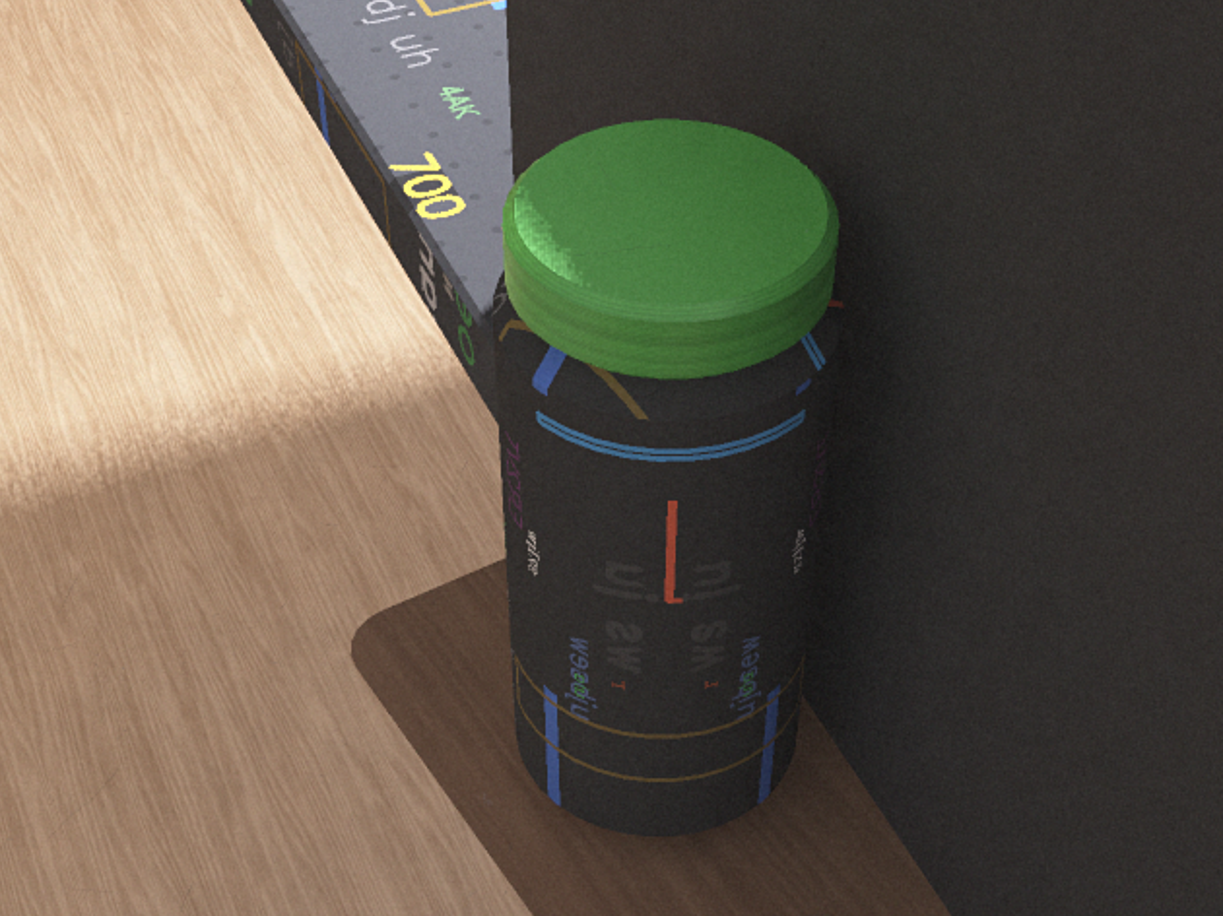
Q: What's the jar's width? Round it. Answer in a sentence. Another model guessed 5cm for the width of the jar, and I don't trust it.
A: I'd say 6cm.
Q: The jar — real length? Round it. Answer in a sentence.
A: It's about 14cm long.
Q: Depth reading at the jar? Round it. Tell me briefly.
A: Somewhere near 32cm.
